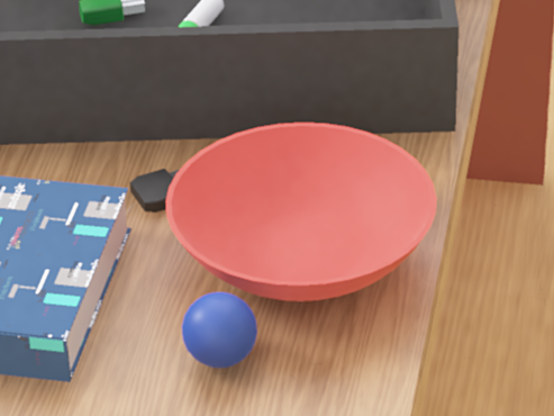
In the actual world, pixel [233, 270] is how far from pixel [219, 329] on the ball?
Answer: 87 mm
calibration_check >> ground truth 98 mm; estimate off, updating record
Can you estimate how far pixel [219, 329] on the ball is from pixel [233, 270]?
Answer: 98 mm
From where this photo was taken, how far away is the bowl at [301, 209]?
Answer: 1421 mm
